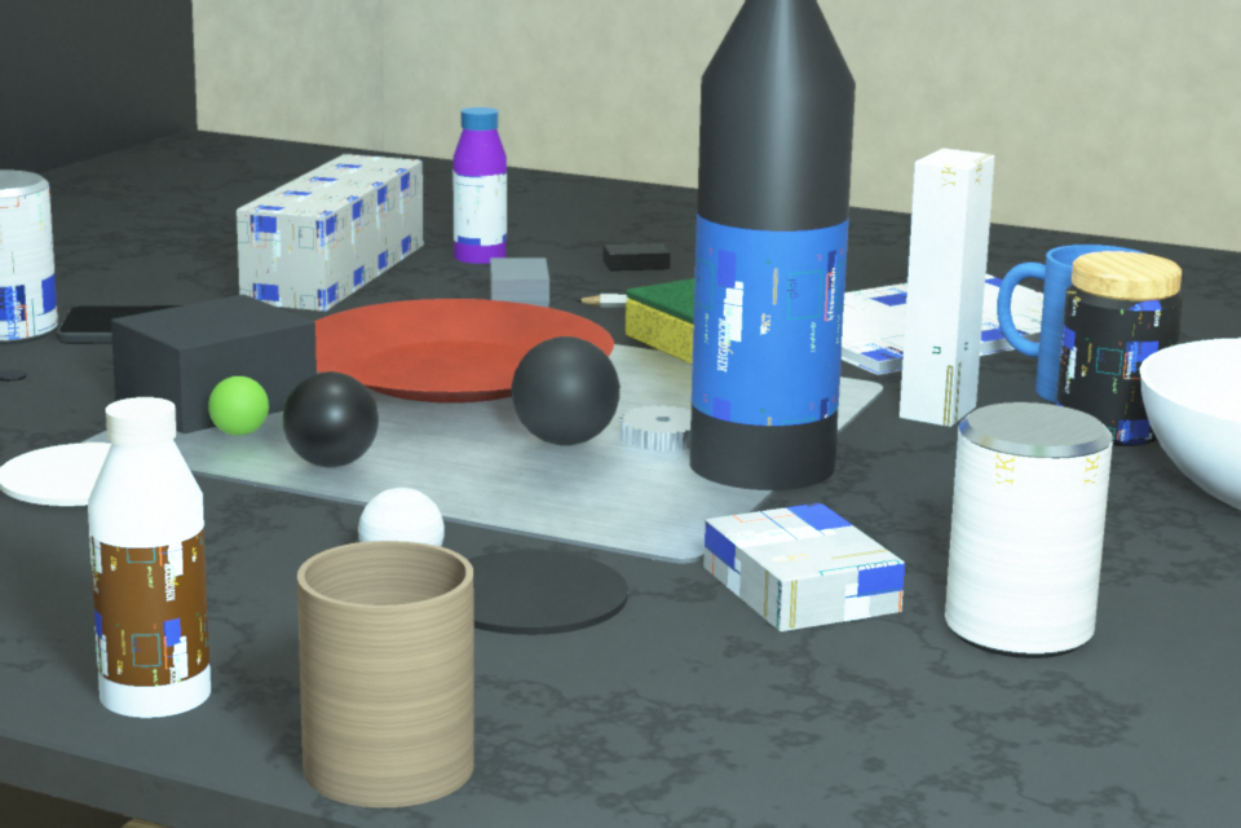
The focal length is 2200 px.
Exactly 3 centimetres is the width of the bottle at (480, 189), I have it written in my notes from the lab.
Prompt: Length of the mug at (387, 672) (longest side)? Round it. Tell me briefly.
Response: 8 centimetres.

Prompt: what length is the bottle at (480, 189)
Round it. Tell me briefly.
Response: It's 9 centimetres long.

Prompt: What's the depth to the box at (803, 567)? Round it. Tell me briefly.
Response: That's 80 centimetres.

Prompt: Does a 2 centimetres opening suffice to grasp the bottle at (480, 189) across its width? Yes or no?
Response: no

